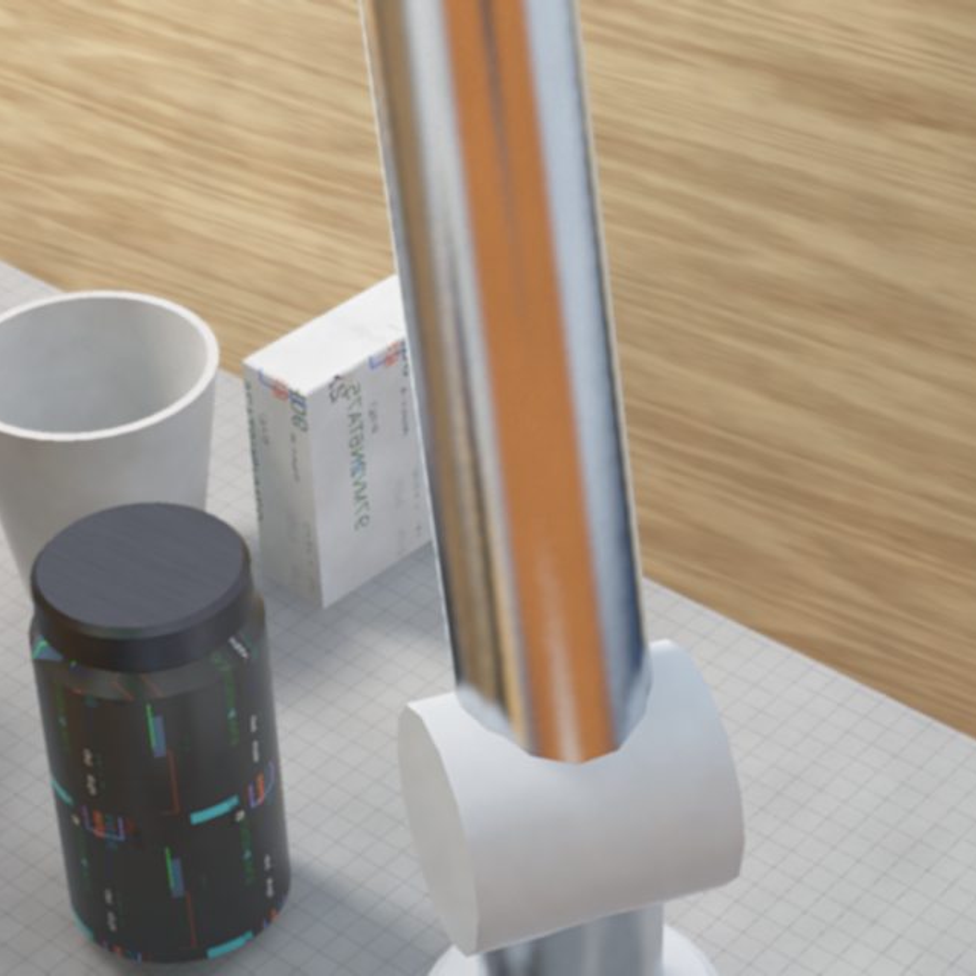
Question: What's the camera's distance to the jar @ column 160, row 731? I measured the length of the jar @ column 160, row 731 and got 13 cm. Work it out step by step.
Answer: Real size = 13.0 cm (your figure)
Edge pixels: (129, 503), (194, 959)
Apparent size = sqrt((194 - 129)^2 + (959 - 503)^2) = 461 px
Focal length ≈ 2940 px
Distance = focal length * real size / apparent size = 2940 * 13.0 / 461 = 82.9 cm
